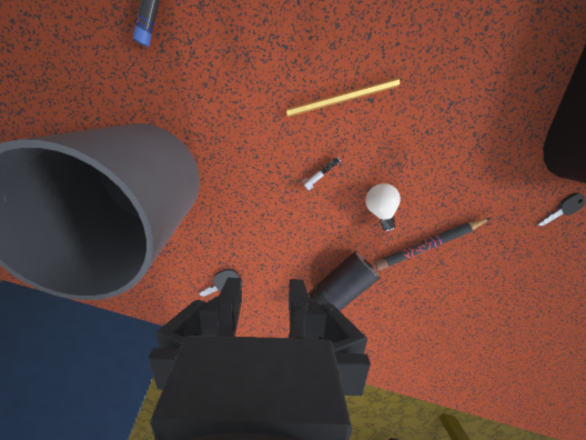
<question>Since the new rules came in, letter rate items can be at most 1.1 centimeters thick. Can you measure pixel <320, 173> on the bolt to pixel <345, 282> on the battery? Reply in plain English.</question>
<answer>That's roughly 9.9 centimeters.</answer>
